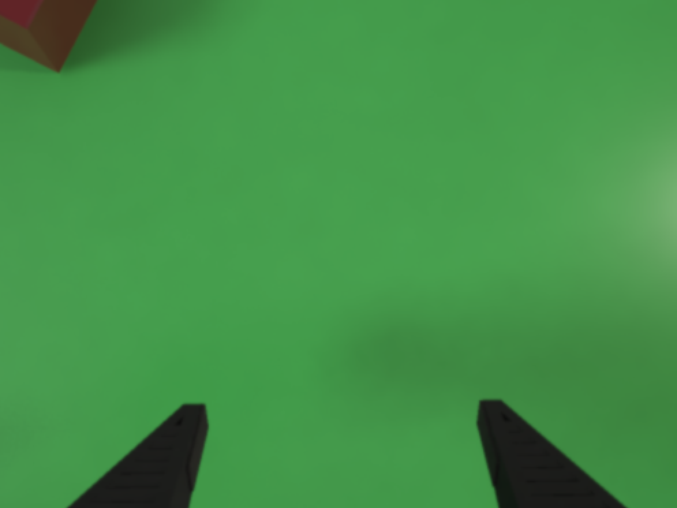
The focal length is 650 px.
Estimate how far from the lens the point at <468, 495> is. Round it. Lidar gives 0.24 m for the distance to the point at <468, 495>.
0.24 m
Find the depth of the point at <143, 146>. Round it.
0.21 m
